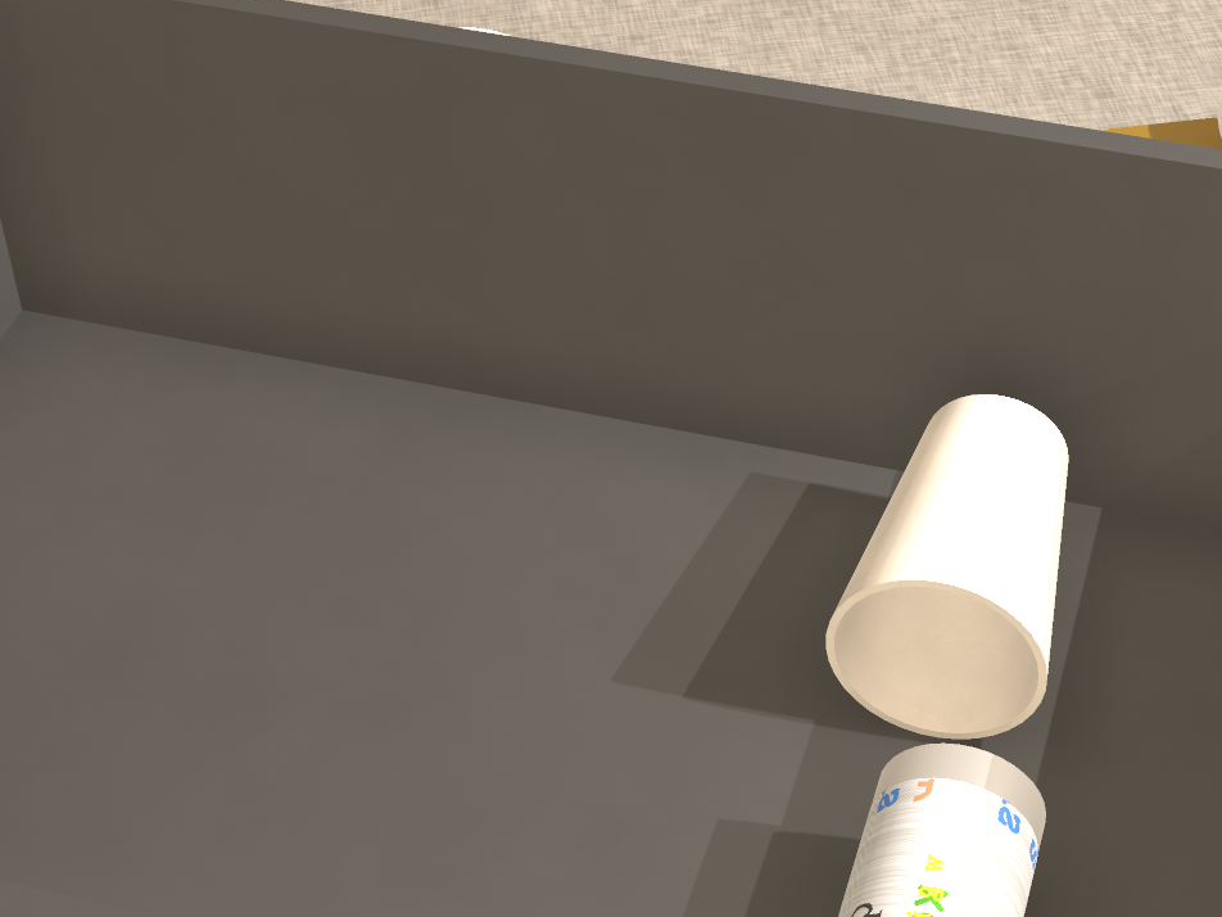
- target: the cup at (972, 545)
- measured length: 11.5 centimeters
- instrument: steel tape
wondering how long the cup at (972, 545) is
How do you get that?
True size: about 11.5 cm (as stated)
No estimate is needed, so the answer is 11.5 cm.
